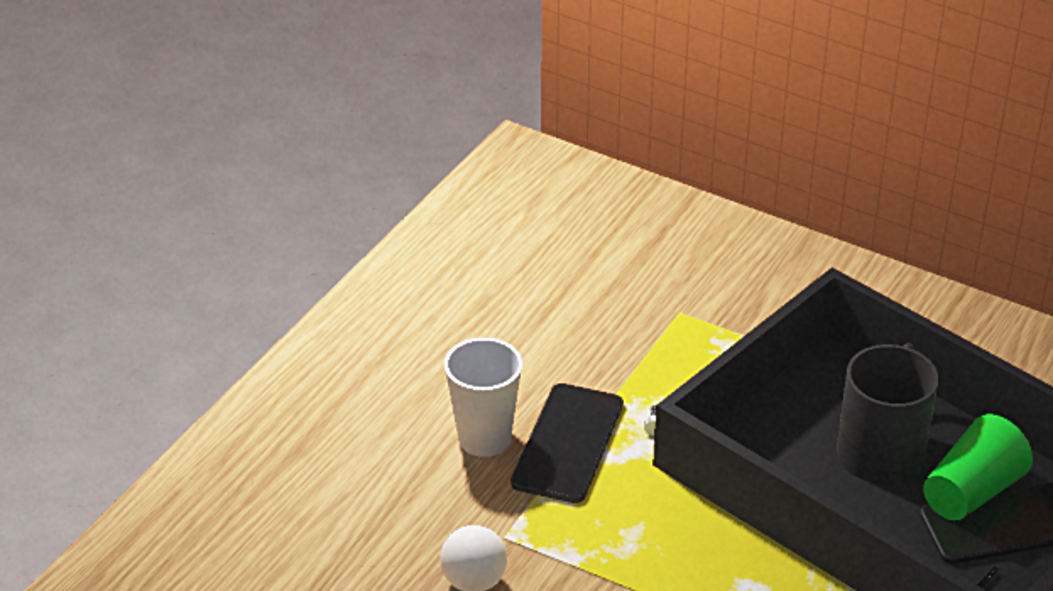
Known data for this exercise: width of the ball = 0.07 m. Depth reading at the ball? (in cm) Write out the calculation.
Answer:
Real size = 7.0 cm (as stated)
Opposite edges: (450, 582), (497, 535)
Apparent size = sqrt((497 - 450)^2 + (582 - 535)^2) = 66 px
Focal length ≈ 2230 px
Depth = focal length * real size / apparent size = 2230 * 7.0 / 66 = 236.5 cm
